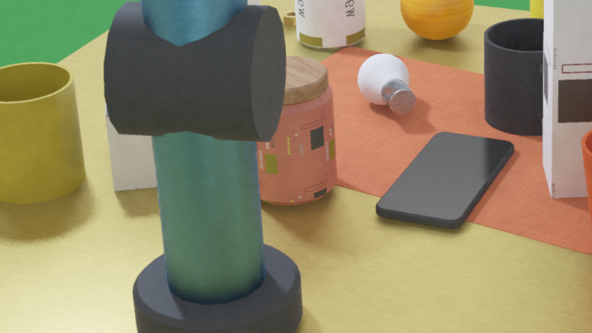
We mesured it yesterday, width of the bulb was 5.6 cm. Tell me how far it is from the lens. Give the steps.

True size = 5.6 cm (your figure)
Opposite edges: (362, 92), (409, 78)
Apparent size = sqrt((409 - 362)^2 + (92 - 78)^2) = 49 px
Focal length: about 1450 px
Distance = focal length * true size / apparent size = 1450 * 5.6 / 49 = 165.7 cm
